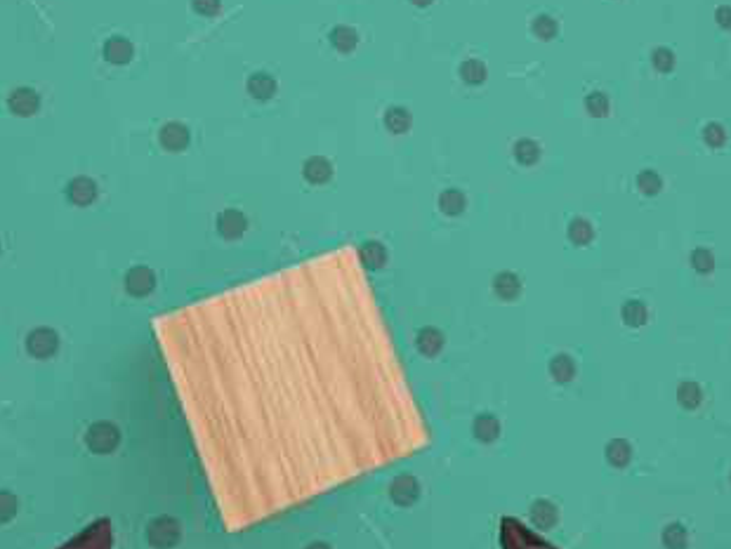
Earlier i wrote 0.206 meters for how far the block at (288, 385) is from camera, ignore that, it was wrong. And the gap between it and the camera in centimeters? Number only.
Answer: 16.1
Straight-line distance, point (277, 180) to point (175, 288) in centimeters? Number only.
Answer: 5
